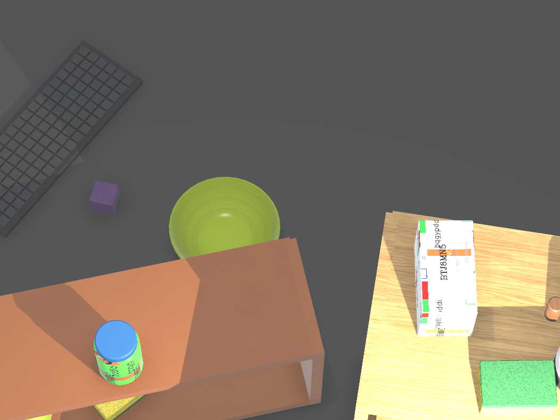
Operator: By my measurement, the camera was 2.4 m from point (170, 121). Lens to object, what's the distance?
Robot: 2.4 m
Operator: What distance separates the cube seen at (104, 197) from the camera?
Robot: 2.32 m
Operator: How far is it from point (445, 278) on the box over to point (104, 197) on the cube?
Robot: 0.68 m
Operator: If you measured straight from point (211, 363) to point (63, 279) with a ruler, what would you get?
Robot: 0.31 m
